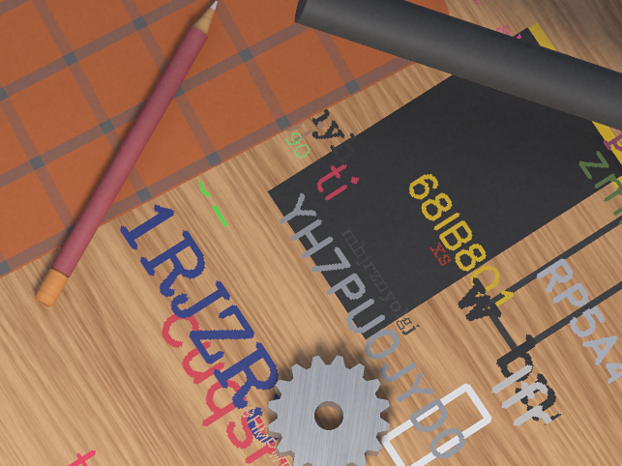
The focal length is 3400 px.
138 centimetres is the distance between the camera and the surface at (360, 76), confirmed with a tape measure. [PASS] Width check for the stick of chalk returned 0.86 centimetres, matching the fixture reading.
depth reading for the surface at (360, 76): 138 centimetres.
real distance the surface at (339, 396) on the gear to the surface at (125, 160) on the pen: 13 centimetres.
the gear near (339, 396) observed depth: 134 centimetres.
